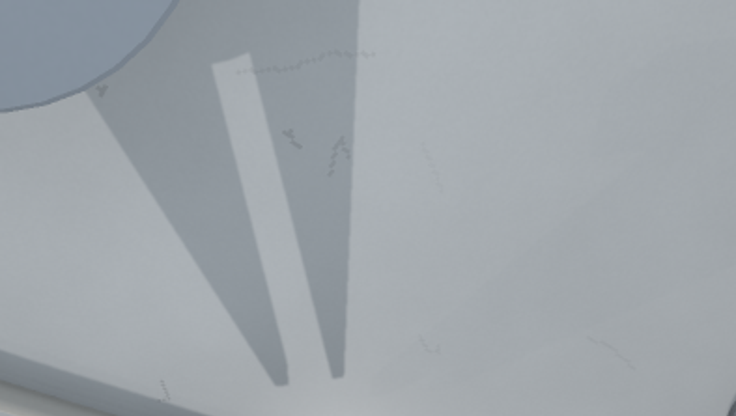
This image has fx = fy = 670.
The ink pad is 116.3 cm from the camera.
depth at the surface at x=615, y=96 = 11.9 cm
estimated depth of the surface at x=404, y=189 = 12 cm
